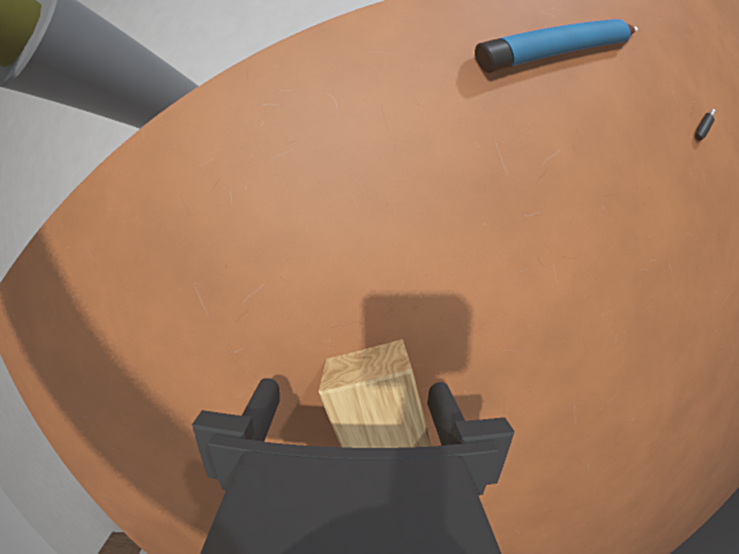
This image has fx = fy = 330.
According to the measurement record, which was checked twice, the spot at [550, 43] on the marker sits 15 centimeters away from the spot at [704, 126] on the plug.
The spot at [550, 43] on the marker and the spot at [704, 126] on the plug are 15 centimeters apart.
